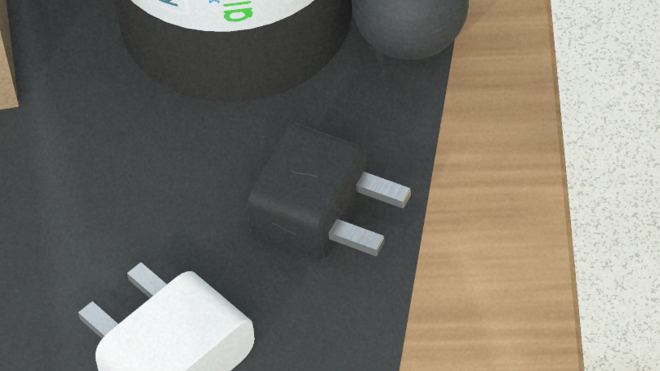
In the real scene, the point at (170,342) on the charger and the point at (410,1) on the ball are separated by 16 cm, point to point.
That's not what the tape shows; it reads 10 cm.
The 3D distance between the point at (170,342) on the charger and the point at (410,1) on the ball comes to 10 cm.
